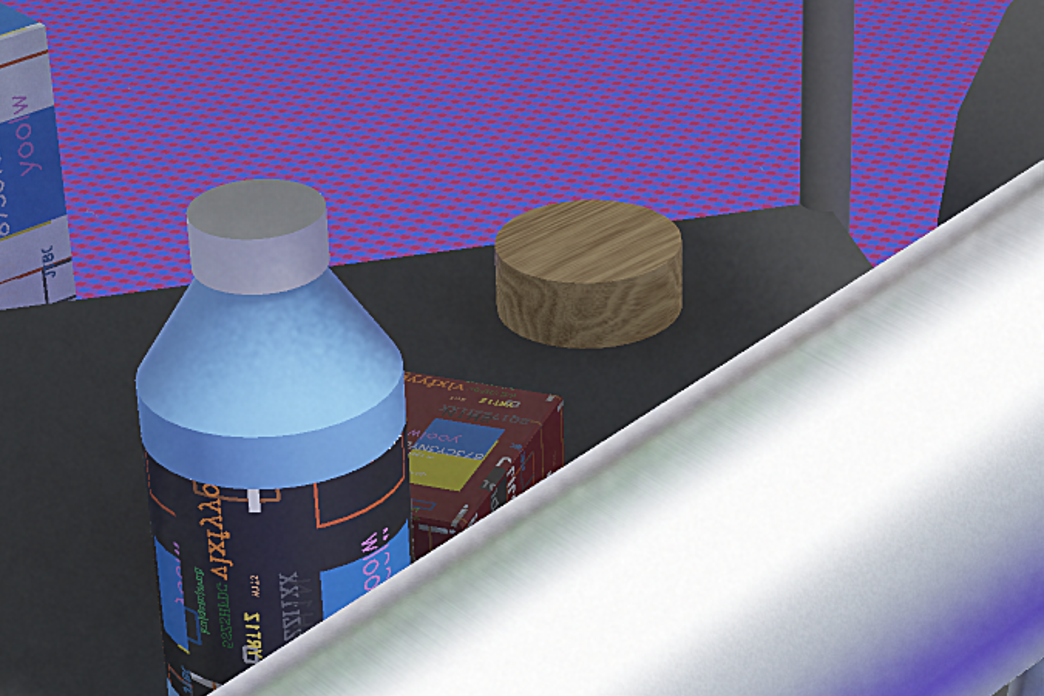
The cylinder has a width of 5 cm.
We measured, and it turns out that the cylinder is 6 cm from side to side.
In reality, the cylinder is 6 cm wide.
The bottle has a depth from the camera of 81 cm.
